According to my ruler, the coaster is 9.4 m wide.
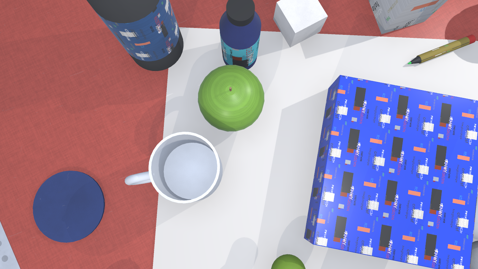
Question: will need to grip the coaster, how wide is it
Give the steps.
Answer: 9.4 m can't be right, so I'll go by the picture.
Depth ≈ 49.5 cm
Opposite edges: (32, 206), (104, 206)
Size in the image = 104 − 32 = 72 px
Focal length ≈ 380 px
Actual size = depth × size in the image ÷ focal length = 49.5 × 72 ÷ 380 = 9.4 cm
